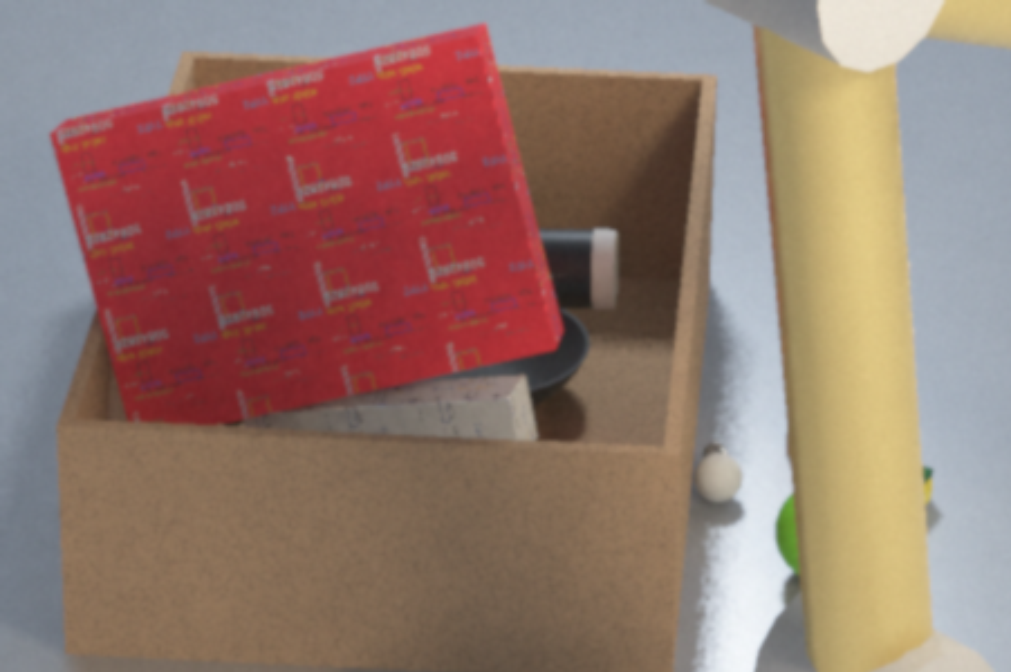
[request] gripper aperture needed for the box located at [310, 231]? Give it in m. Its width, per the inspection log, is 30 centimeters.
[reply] 0.3m
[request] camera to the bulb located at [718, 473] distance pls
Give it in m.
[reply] 3.48m
